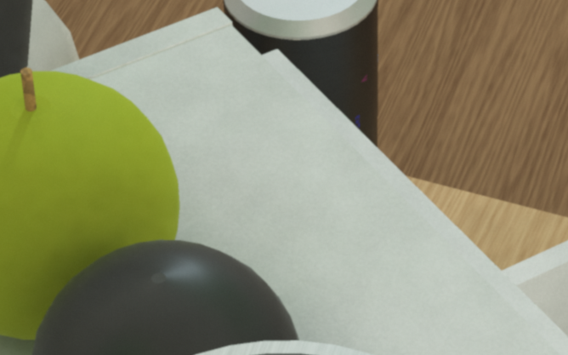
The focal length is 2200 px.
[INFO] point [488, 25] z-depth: 1996 mm
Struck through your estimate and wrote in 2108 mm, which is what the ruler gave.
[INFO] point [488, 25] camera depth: 2108 mm
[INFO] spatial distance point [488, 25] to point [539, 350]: 1601 mm
